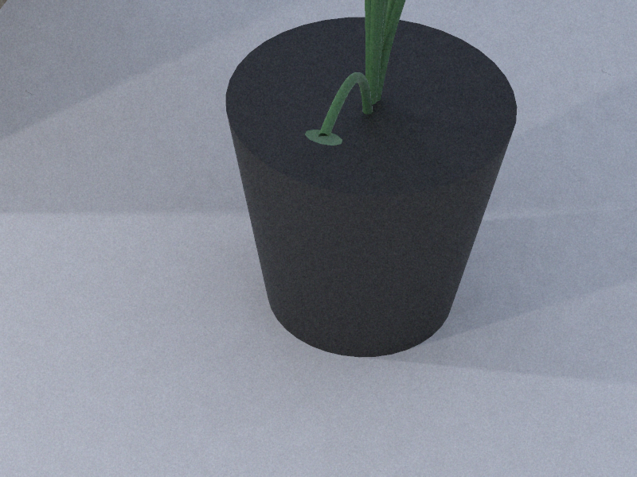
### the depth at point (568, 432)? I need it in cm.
77.8 cm

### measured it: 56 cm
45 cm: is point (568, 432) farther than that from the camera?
yes

